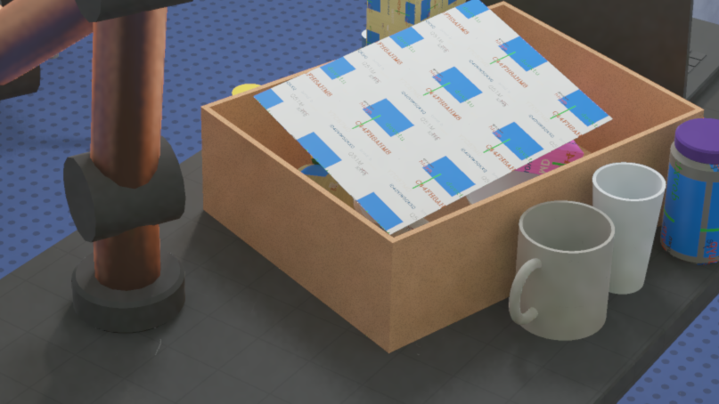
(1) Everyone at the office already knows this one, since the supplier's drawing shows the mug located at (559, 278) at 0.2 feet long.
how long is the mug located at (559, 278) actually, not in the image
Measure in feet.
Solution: 0.2
